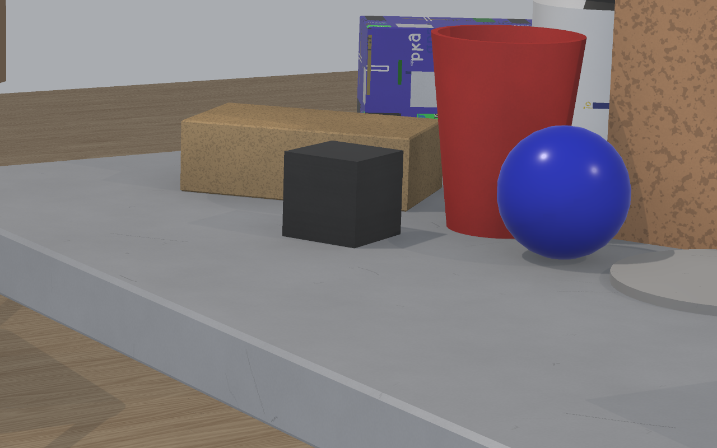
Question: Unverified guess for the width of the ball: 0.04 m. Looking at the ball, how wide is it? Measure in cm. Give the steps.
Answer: Depth ≈ 88.6 cm
Endpoints: (497, 192), (631, 192)
Span in the image = 631 - 497 = 134 px
Focal length ≈ 2120 px
Physical span = depth × span in the image / focal length = 88.6 × 134 / 2120 = 5.6 cm
